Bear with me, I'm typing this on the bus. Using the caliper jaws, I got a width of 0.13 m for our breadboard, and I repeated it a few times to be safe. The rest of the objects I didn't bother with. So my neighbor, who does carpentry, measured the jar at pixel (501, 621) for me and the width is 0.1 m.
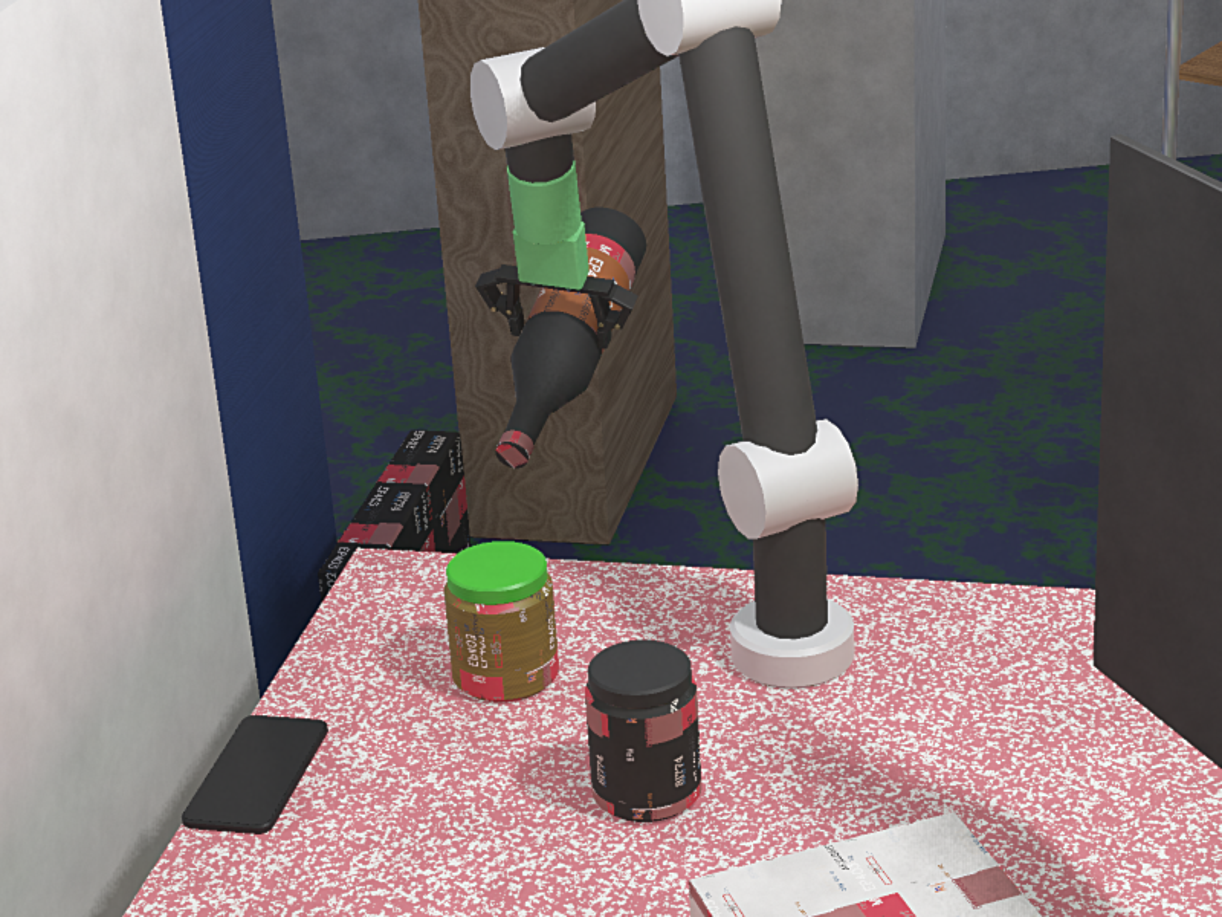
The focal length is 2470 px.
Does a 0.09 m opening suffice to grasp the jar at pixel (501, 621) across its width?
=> no
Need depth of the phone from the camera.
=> 2.23 m
